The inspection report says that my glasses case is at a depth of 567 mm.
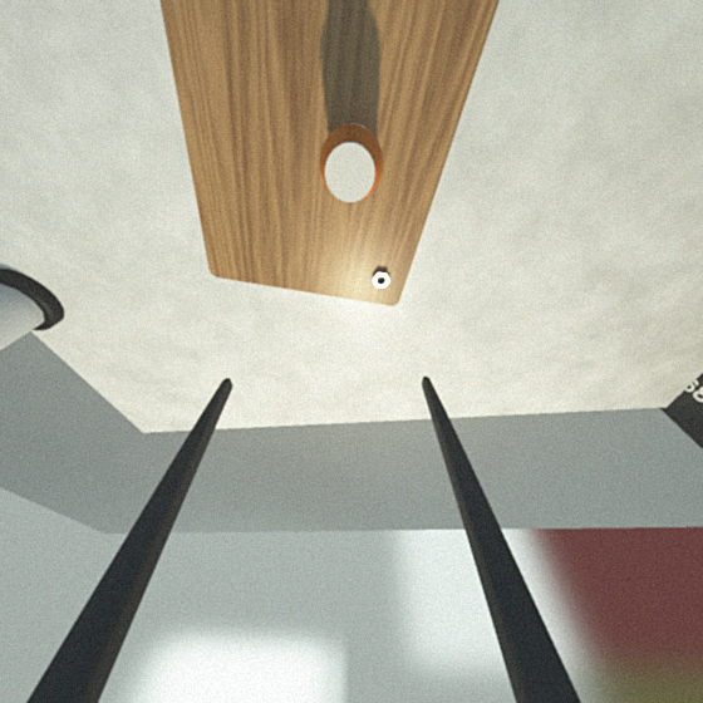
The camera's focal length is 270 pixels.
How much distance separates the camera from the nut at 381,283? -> Around 350 mm.
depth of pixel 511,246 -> Around 322 mm.
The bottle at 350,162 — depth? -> Around 157 mm.
